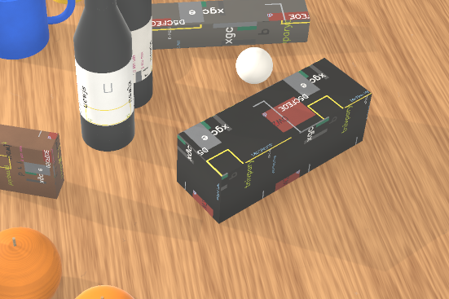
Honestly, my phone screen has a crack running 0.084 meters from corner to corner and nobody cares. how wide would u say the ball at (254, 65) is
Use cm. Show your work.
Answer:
Depth ≈ 108.7 cm
Endpoints: (236, 65), (272, 65)
Size in the image = 272 − 236 = 36 px
Focal length ≈ 940 px
Physical size = depth × size in the image / focal length = 108.7 × 36 / 940 = 4.2 cm
